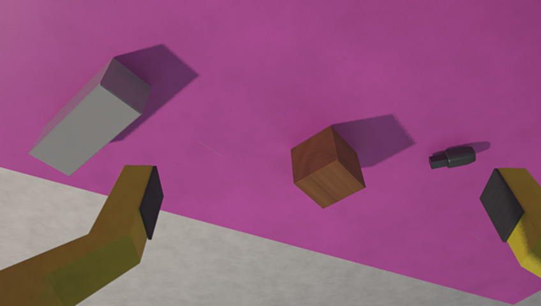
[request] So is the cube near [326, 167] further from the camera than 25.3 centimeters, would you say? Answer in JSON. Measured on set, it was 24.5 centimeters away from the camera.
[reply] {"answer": false}
